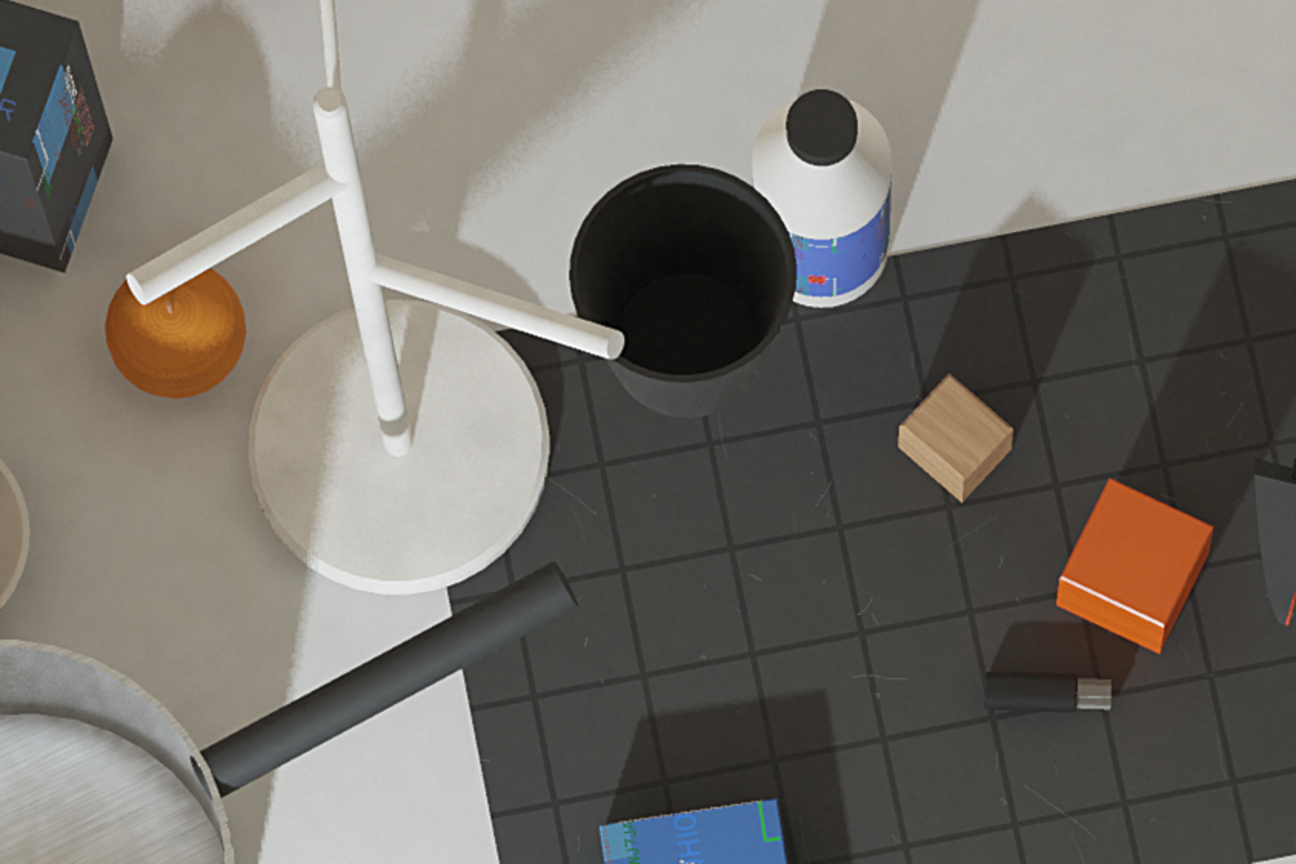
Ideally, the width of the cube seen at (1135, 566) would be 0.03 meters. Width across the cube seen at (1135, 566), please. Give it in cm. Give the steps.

Depth ≈ 331.4 cm
Endpoints: (1079, 538), (1188, 592)
Apparent size = sqrt((1188 - 1079)^2 + (592 - 538)^2) = 122 px
Focal length ≈ 7760 px
Physical size = depth * apparent size / focal length = 331.4 * 122 / 7760 = 5.2 cm
